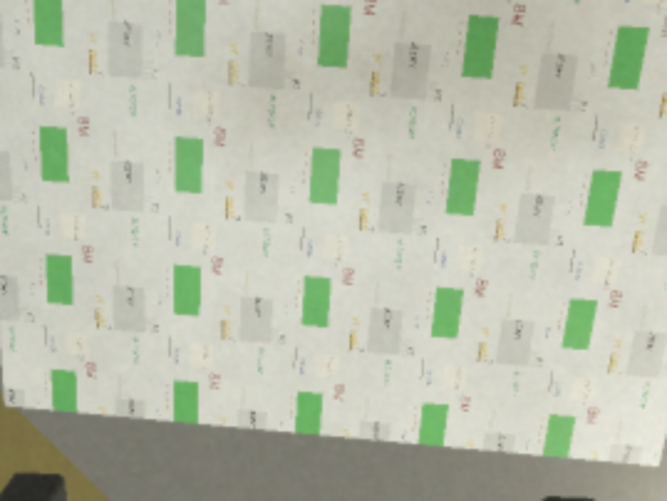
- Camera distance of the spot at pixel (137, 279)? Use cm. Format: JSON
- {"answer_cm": 35.4}
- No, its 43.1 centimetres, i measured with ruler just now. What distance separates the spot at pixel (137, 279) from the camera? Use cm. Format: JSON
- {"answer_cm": 43.1}
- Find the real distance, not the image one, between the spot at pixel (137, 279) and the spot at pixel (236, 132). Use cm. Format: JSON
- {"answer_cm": 9.6}
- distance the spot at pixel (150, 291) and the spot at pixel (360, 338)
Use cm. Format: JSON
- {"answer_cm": 11.4}
